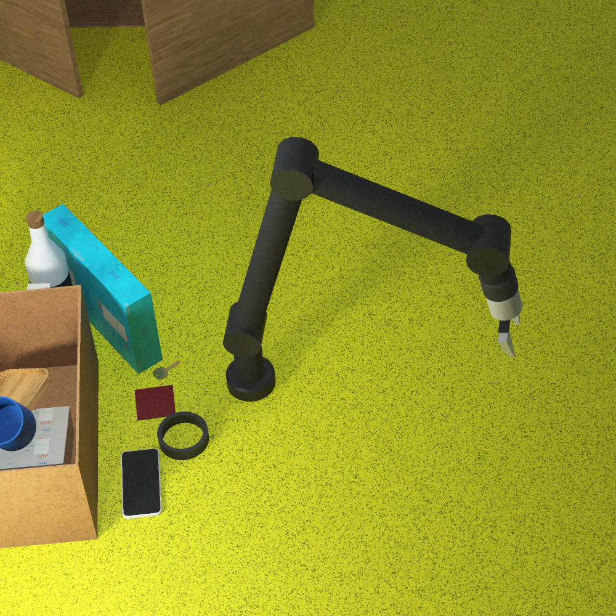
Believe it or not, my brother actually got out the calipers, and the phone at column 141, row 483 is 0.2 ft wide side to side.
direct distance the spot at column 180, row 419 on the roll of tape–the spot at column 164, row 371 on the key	0.4 ft
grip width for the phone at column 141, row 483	0.2 ft
